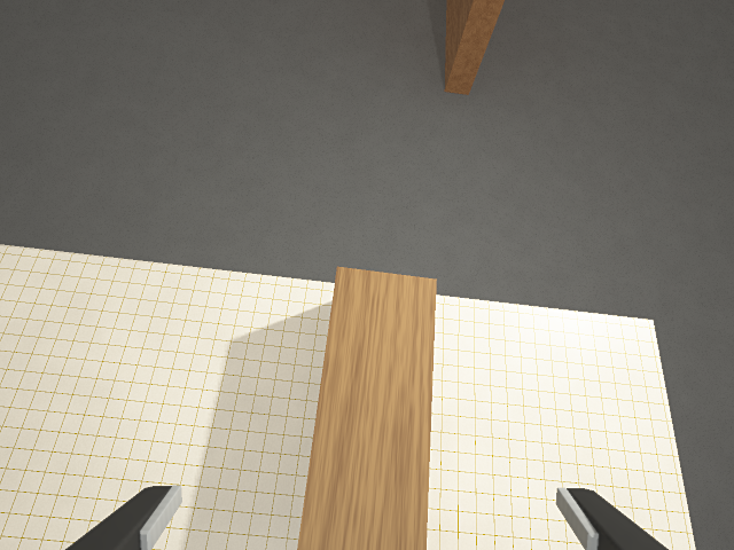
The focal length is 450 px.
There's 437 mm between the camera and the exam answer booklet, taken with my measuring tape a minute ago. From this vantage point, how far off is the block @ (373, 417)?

about 188 mm

